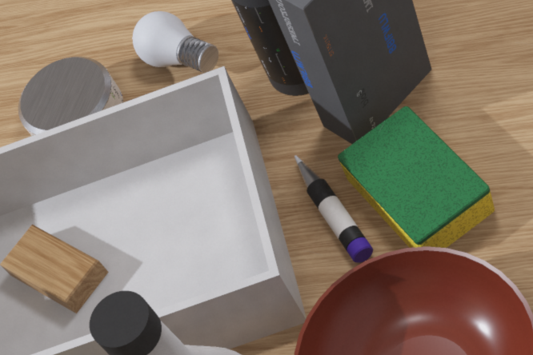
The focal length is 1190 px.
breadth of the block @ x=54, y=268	4 cm
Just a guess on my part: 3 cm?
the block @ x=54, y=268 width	4 cm
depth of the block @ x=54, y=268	93 cm
